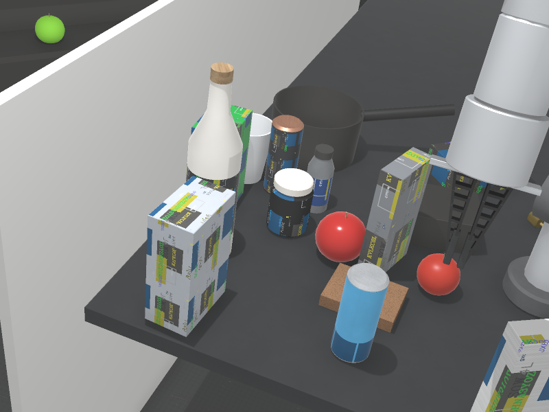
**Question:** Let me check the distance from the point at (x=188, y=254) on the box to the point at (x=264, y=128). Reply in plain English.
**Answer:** Somewhere around 44.4 cm.

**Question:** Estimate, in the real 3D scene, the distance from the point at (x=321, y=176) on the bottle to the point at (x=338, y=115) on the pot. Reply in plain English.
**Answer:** Close to 27.7 cm.

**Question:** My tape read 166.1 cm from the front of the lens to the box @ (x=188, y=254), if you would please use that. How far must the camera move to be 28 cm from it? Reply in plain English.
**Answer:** Going by the figure you gave, it's 138.1 cm.

